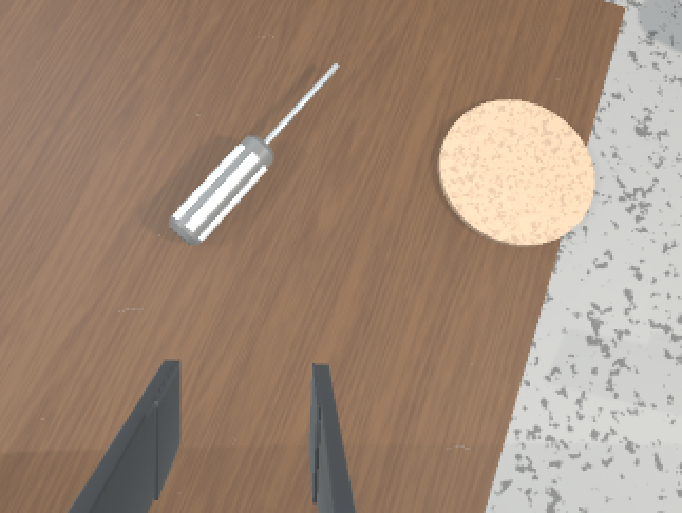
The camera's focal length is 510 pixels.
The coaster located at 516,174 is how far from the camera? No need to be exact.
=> 29 cm
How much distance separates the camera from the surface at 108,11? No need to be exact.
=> 29 cm
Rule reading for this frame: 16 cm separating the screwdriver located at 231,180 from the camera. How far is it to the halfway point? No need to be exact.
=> 8 cm
